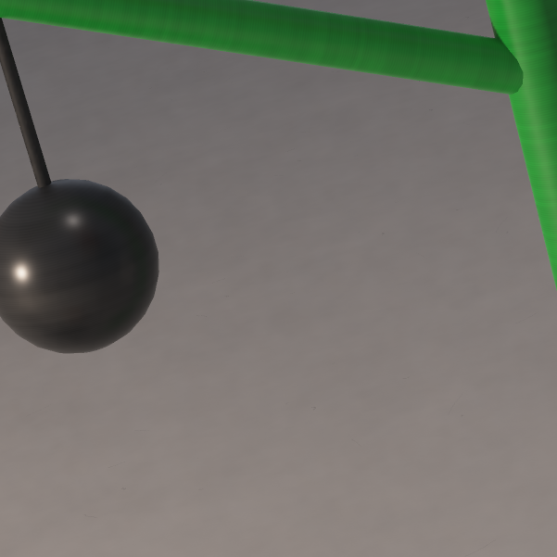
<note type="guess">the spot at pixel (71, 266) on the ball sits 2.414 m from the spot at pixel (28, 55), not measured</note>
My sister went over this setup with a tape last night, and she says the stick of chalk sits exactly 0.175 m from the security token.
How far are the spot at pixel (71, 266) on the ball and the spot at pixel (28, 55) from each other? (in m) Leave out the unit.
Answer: 2.108
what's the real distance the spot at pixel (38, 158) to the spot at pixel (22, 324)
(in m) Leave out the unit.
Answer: 0.041
